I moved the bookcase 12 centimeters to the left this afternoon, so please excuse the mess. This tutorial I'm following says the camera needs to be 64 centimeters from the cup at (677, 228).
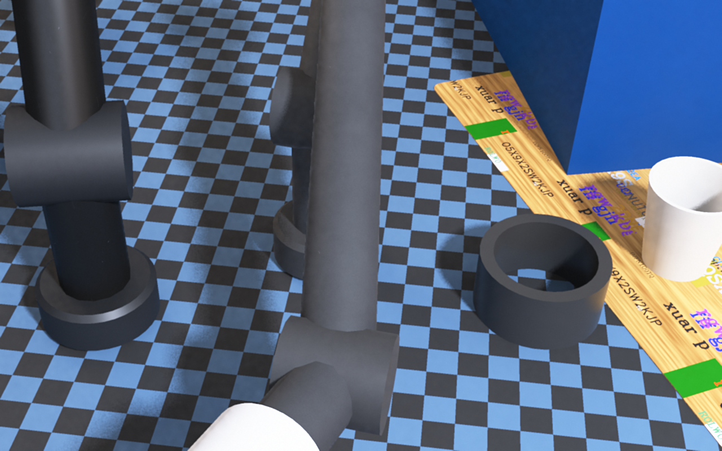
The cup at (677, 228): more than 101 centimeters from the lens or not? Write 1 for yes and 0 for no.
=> 0
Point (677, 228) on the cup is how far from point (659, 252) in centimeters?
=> 3
